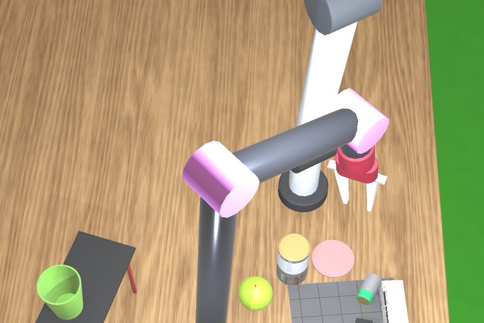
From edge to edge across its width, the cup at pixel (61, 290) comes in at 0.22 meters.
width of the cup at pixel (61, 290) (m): 0.22
